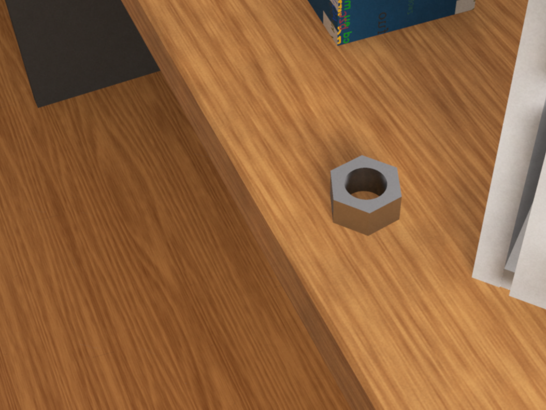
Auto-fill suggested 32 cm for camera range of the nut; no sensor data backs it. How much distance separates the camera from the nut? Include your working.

True size ≈ 2.7 cm
Edges: (330, 199), (400, 192)
Size in pixels = √((400 − 330)² + (199 − 192)²) = 70 px
Focal length ≈ 970 px
Distance from the camera = focal length × true size / size in pixels = 970 × 2.7 / 70 = 37.4 cm
